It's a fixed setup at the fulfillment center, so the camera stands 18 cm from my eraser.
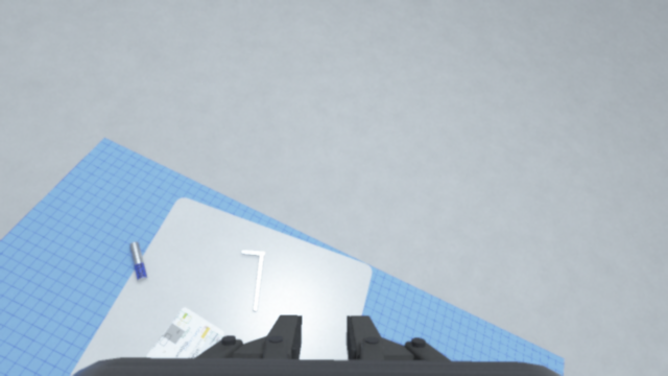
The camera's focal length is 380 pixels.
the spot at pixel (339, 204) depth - 127.5 cm
